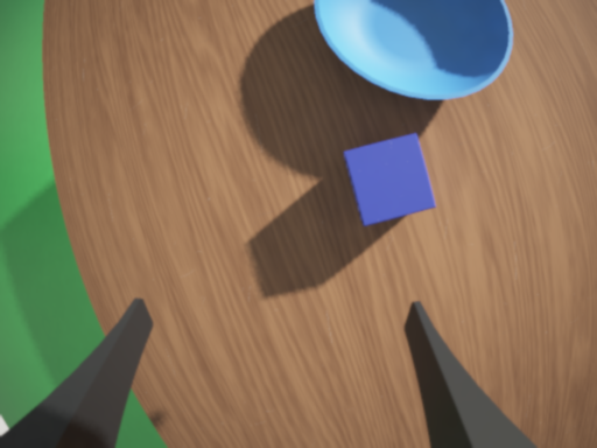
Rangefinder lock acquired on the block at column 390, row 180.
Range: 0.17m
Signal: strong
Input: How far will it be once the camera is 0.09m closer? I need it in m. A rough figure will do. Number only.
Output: 0.08
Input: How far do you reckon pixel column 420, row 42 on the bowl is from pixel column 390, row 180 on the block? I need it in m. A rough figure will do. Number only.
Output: 0.12
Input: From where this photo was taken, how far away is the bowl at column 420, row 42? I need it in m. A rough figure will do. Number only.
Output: 0.19
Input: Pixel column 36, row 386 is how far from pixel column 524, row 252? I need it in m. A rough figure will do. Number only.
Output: 2.95
